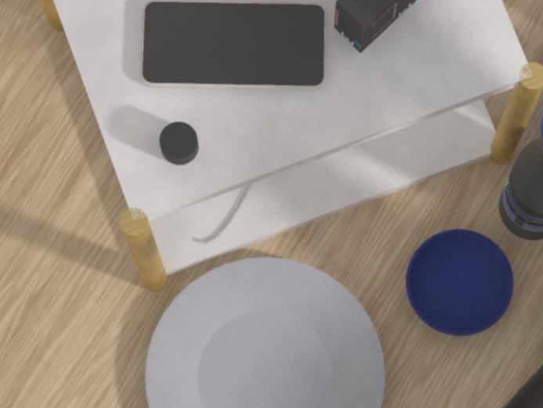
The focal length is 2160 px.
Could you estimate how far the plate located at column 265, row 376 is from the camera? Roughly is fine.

Roughly 186 cm

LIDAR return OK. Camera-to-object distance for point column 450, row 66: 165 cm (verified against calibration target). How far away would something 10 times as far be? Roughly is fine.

1650 cm

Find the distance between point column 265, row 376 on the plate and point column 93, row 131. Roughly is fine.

Roughly 27 cm

